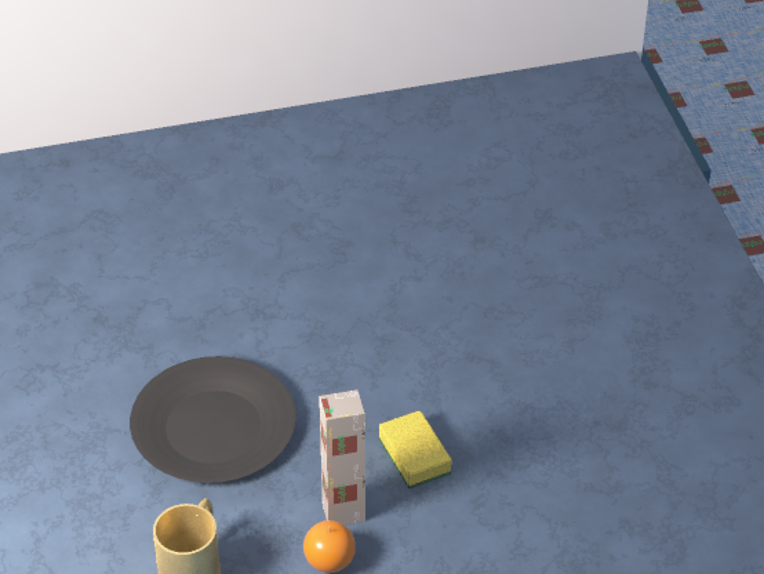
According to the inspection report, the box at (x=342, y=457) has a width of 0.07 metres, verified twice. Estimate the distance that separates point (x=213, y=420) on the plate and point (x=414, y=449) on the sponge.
0.36 metres
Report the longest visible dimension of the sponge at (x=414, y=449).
0.13 metres
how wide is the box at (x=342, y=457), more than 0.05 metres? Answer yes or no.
yes
